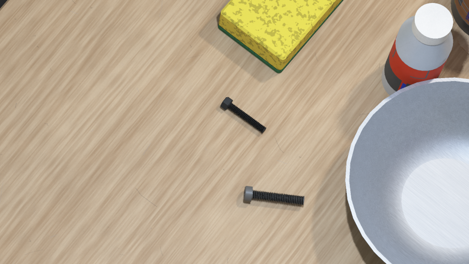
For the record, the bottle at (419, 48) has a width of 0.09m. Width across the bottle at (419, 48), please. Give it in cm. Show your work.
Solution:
Real span: about 9.0 cm (your figure)
No estimate is needed, so the answer is 9.0 cm.
